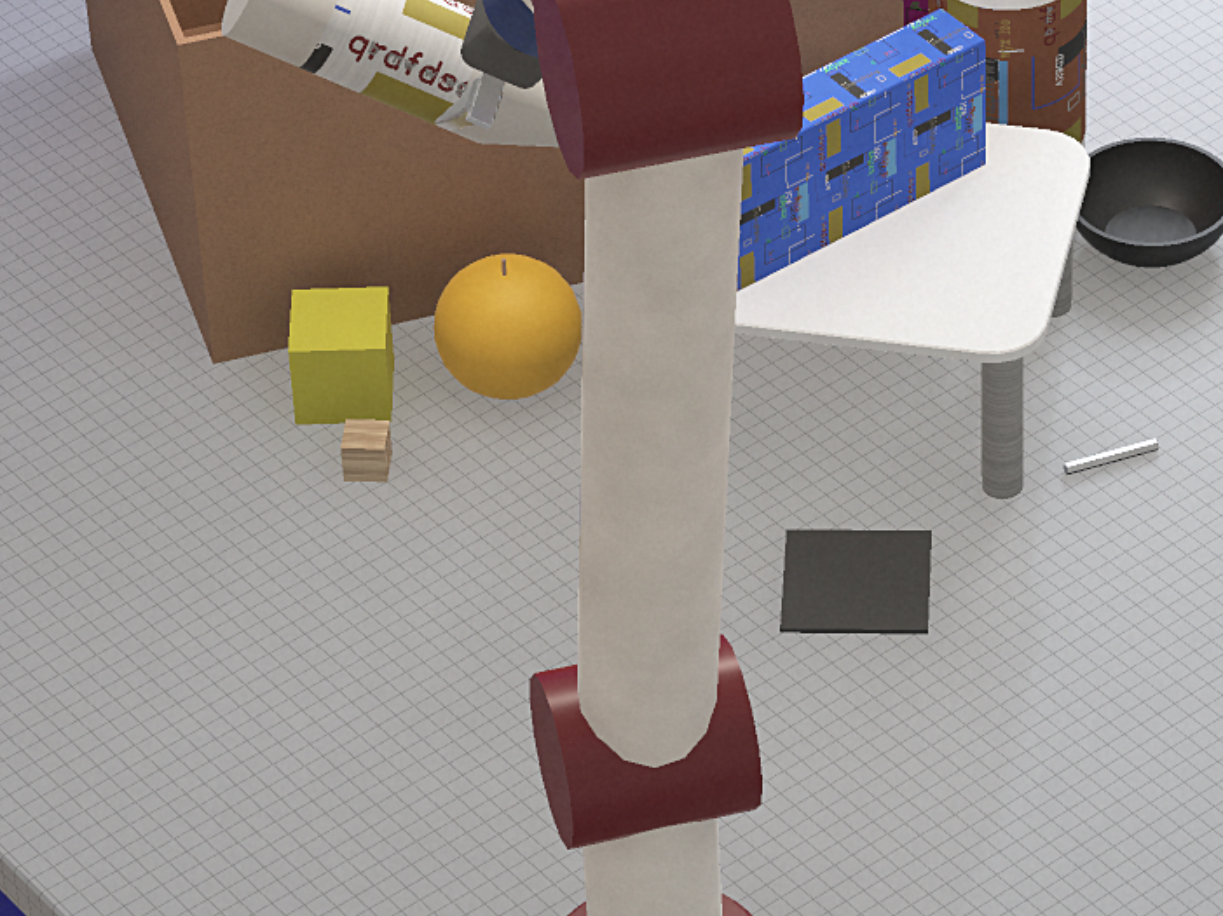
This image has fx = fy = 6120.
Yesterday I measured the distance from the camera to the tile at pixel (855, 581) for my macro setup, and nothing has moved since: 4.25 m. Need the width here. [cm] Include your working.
Depth = 425.0 cm, as given
Edge pixels: (784, 580), (929, 582)
Span in pixels = sqrt((929 - 784)**2 + (582 - 580)**2) = 145 px
True span = depth * span in pixels / focal length = 425.0 * 145 / 6120 = 10.1 cm
